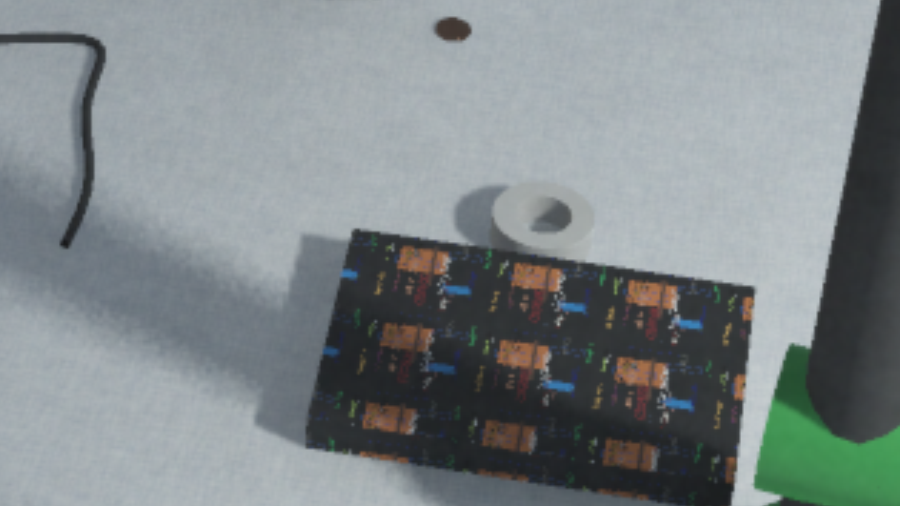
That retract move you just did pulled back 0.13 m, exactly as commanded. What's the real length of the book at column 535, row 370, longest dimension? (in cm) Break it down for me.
Distance ≈ 179.4 cm
Endpoints: (328, 336), (740, 400)
Span in pixels = √((740 − 328)² + (400 − 336)²) = 417 px
Focal length ≈ 3380 px
True span = distance × span in pixels / focal length = 179.4 × 417 / 3380 = 22.1 cm
